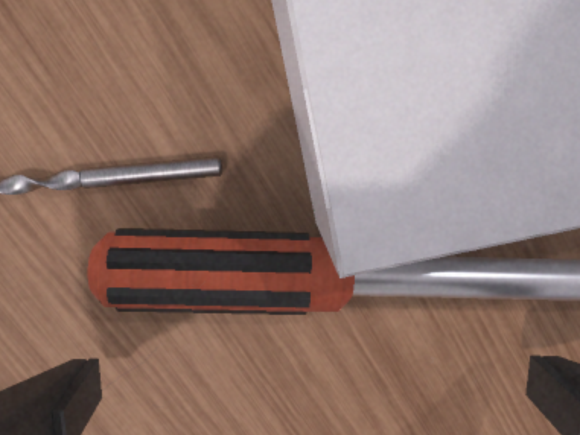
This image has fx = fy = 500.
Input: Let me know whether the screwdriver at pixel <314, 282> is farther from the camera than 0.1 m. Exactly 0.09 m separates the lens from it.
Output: no
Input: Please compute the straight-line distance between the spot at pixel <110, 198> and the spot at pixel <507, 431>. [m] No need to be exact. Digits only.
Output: 0.1
